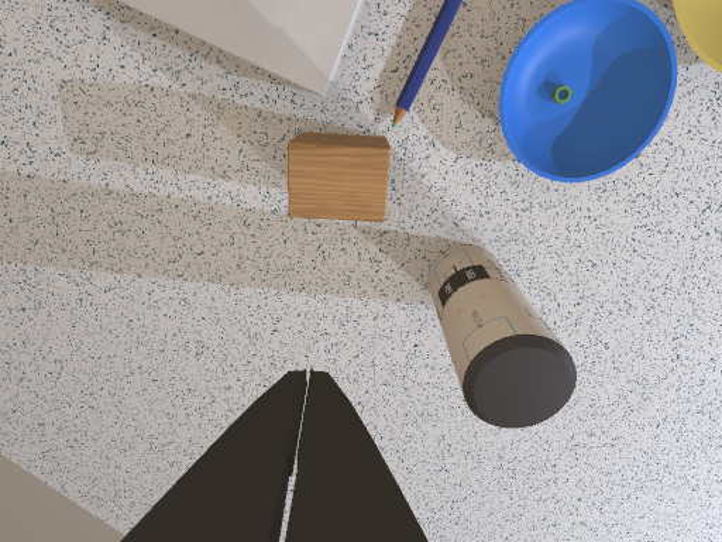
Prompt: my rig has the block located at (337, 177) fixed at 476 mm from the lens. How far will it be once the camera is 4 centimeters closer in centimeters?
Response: 43.6

